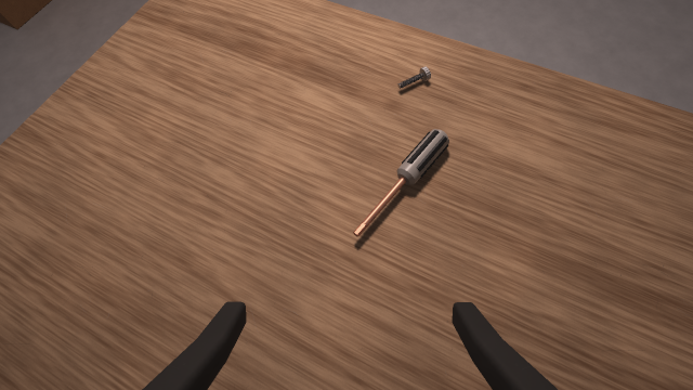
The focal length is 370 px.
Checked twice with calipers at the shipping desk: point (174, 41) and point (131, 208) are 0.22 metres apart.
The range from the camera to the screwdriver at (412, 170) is 0.337 metres.
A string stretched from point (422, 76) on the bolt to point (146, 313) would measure 0.348 metres.
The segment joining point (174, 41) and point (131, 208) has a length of 0.22 metres.
